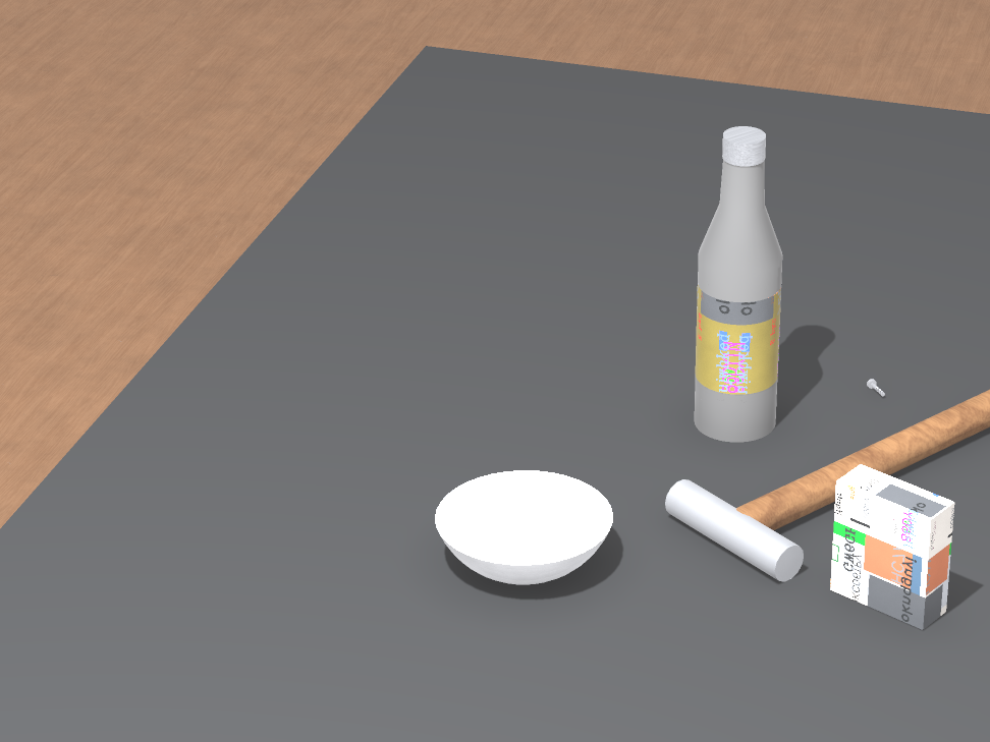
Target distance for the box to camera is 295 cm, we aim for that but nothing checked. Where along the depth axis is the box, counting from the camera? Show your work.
Actual span ≈ 8.0 cm
Edges: (833, 542), (950, 551)
Apparent span = √((950 - 833)² + (551 - 542)²) = 117 px
Focal length ≈ 2810 px
Distance = focal length · actual span / apparent span = 2810 · 8.0 / 117 = 192.1 cm
